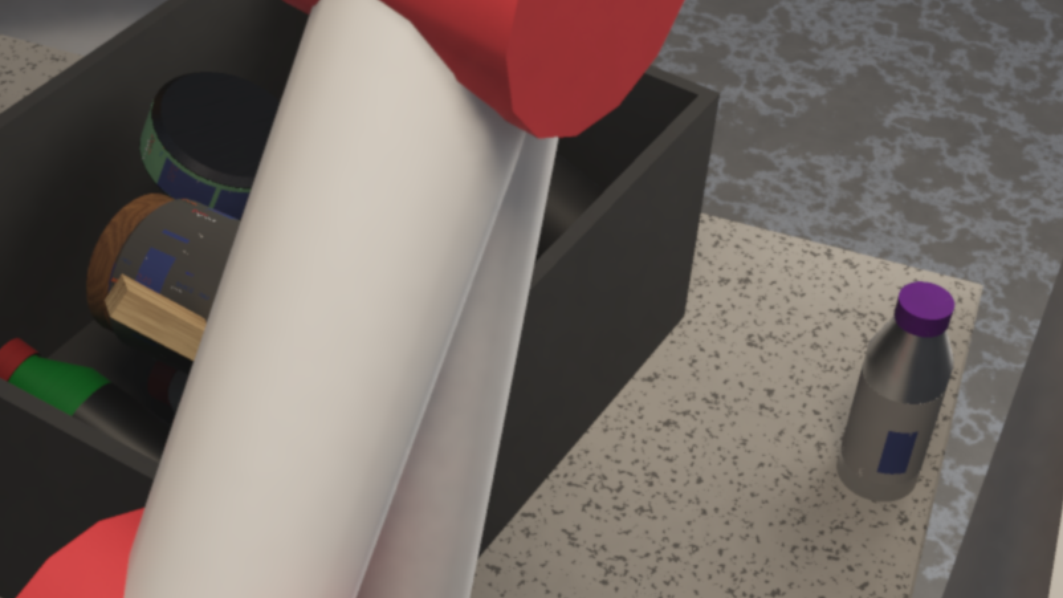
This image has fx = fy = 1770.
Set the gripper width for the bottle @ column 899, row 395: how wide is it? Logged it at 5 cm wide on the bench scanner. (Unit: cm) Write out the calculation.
Actual span = 5.0 cm (from the question)
There's nothing to calculate: the width is 5.0 cm.
